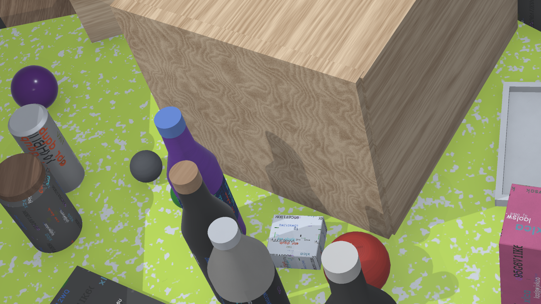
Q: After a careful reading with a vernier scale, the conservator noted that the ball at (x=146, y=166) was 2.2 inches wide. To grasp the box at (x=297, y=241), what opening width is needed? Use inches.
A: 3.5 inches
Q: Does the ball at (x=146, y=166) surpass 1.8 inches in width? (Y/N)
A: Y
